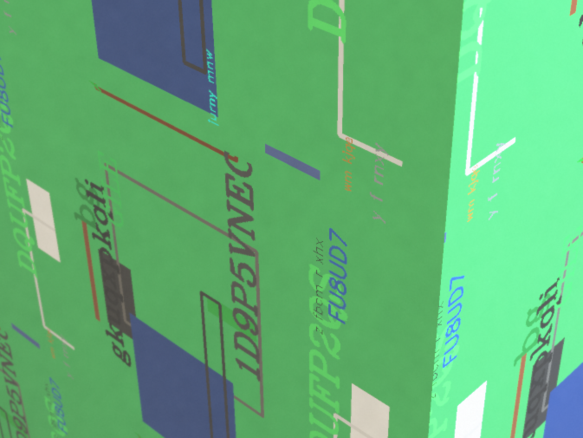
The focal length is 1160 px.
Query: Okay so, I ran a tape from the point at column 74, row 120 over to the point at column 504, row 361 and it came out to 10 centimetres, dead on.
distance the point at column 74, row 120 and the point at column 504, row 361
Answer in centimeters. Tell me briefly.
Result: Based on your figure, 10 cm.
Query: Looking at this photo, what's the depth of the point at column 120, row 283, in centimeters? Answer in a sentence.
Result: The depth is 25.8 cm.
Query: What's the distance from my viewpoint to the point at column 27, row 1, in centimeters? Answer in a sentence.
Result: The depth is 23.2 cm.
